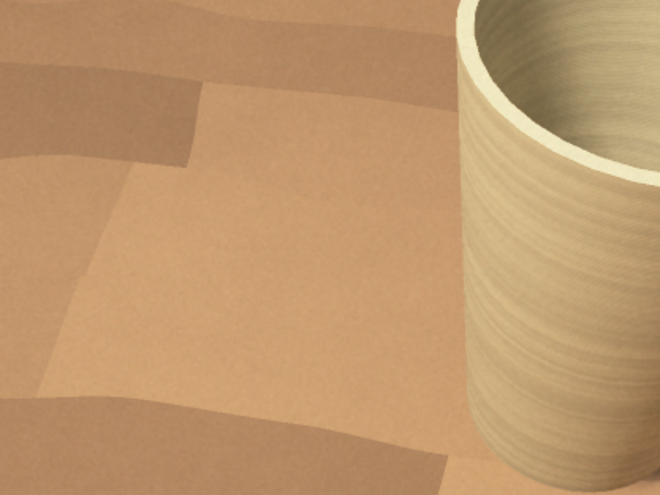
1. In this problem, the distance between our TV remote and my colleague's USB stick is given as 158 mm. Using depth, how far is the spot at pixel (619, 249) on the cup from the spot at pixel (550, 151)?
22 mm
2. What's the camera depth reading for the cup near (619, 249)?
189 mm
